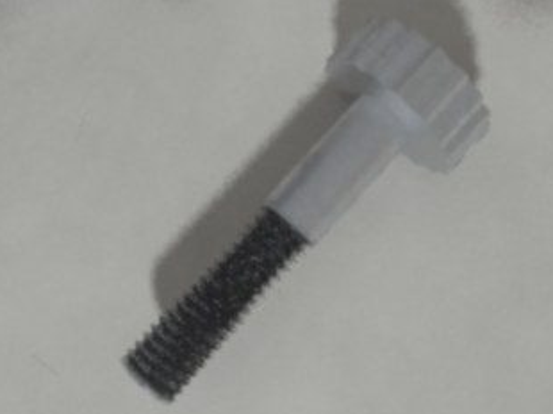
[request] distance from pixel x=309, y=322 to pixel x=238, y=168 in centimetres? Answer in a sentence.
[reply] The segment joining pixel x=309, y=322 and pixel x=238, y=168 has a length of 5.5 centimeters.
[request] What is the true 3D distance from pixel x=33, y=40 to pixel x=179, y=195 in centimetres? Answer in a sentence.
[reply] The distance from pixel x=33, y=40 to pixel x=179, y=195 is 8.4 centimeters.
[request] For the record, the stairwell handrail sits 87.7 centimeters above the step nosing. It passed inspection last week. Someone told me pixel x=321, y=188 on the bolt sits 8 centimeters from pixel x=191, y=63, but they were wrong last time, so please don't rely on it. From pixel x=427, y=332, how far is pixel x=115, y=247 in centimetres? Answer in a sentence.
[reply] The distance from pixel x=427, y=332 to pixel x=115, y=247 is 10.3 centimeters.
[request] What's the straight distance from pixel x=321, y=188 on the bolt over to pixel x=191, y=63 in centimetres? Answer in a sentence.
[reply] A straight line from pixel x=321, y=188 on the bolt to pixel x=191, y=63 would be 8.2 centimeters long.
